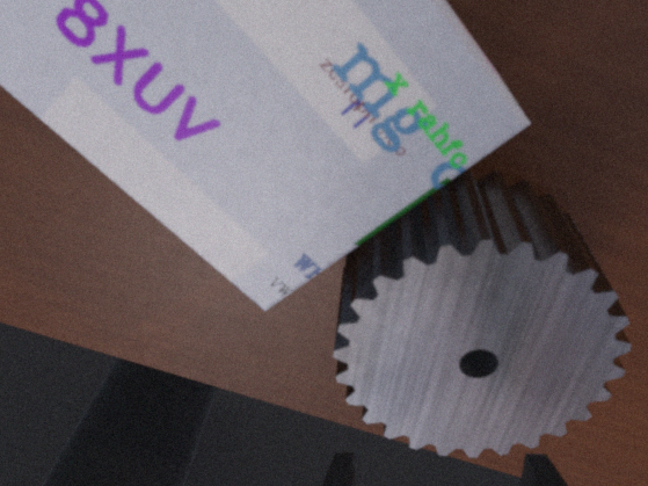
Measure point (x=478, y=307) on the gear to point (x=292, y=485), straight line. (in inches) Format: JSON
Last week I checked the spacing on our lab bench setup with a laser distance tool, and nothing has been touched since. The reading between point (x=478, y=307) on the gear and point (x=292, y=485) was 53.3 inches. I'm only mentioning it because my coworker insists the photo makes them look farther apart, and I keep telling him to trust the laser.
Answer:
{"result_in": 53.3}
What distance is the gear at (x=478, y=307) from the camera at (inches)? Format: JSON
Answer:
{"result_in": 2.5}
